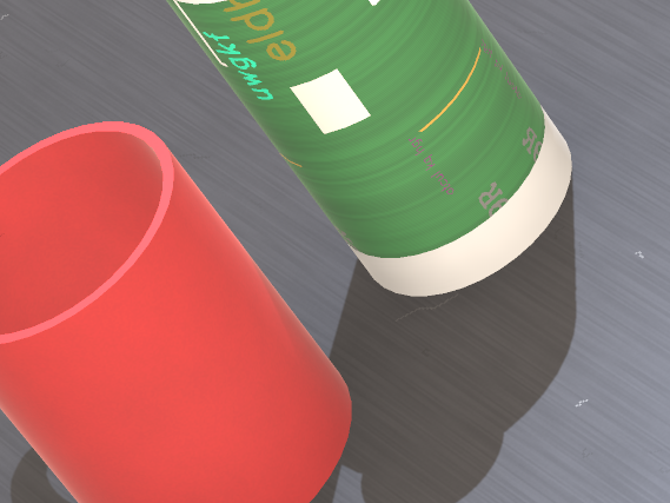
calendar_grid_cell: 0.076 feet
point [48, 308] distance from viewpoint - 4.3 feet
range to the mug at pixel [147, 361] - 4.1 feet
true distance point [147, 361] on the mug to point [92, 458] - 0.1 feet
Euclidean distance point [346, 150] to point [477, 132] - 0.1 feet
